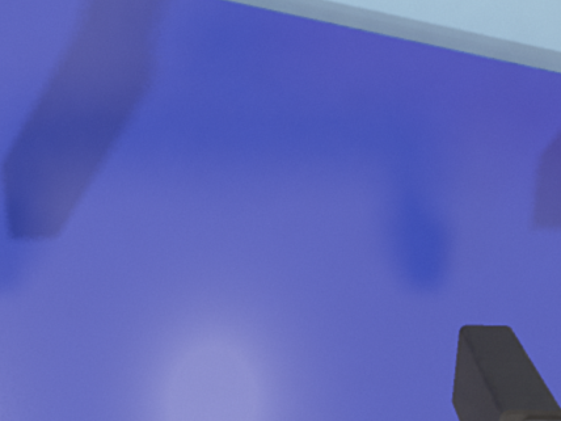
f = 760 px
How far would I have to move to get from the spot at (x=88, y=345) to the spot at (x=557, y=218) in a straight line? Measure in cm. 10.1 cm
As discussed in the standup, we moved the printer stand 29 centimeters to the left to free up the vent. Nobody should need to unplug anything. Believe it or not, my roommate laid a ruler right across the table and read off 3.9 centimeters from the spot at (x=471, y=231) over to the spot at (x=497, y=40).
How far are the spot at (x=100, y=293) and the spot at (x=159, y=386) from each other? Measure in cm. 2.6 cm
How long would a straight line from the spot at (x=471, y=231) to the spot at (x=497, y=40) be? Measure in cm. 3.9 cm
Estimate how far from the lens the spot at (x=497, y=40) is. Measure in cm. 14.4 cm
